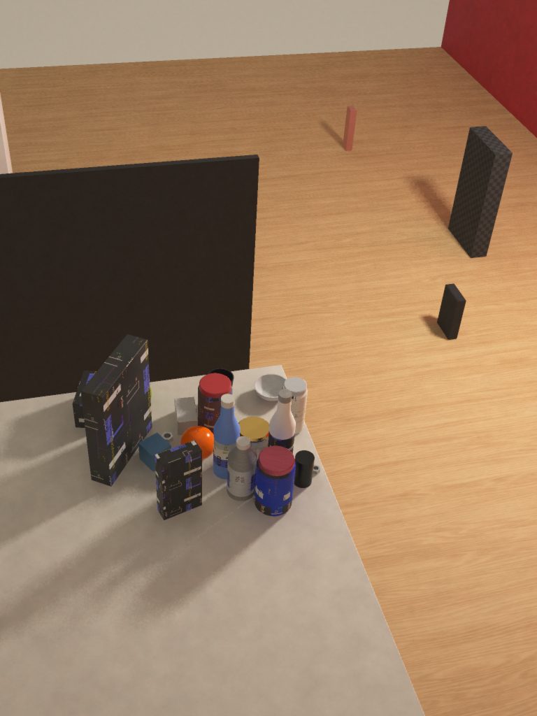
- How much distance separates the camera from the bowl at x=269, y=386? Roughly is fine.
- 2.3 m
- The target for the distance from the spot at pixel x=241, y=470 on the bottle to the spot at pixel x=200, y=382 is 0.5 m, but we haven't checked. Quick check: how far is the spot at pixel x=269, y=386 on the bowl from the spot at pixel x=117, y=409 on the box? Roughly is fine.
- 0.5 m
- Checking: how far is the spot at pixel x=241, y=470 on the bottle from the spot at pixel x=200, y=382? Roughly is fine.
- 0.3 m
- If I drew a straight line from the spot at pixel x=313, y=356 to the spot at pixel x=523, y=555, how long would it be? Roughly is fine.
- 1.2 m
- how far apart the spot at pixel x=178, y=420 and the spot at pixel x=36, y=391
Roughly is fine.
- 0.7 m
